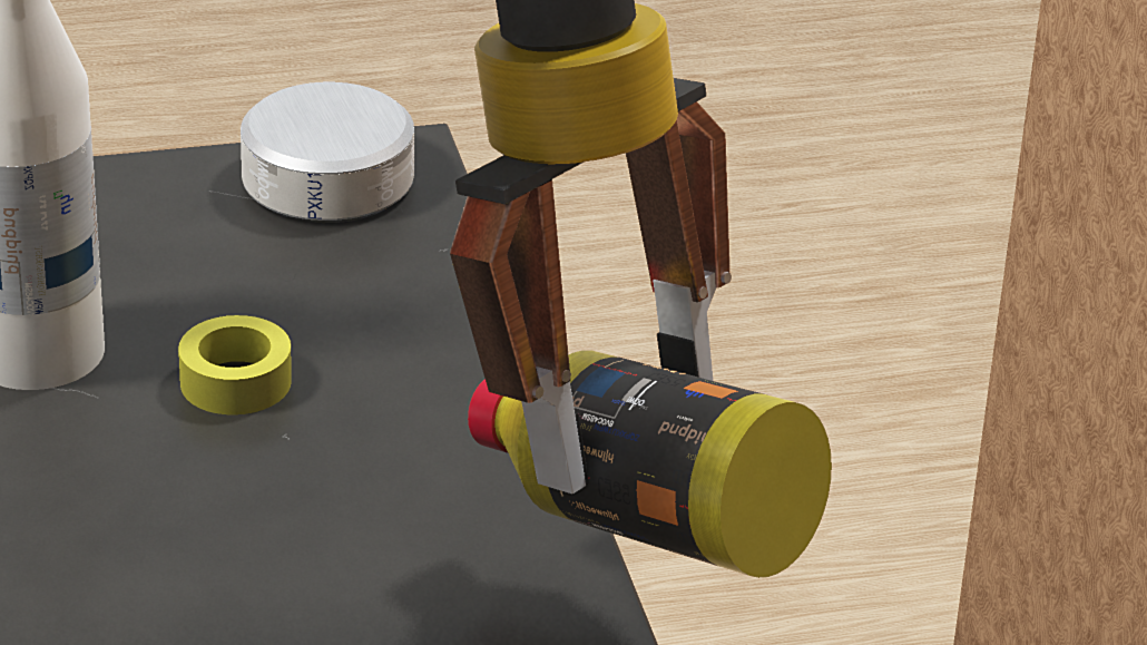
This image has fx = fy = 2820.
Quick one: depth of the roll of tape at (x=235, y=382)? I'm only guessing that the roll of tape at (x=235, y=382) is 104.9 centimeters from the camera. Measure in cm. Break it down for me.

Actual size ≈ 4.8 cm
Edges: (179, 367), (289, 362)
Size in the image = √((289 - 179)² + (367 - 362)²) = 110 px
Distance from the camera = focal length · actual size / size in the image = 2820 · 4.8 / 110 = 123.1 cm
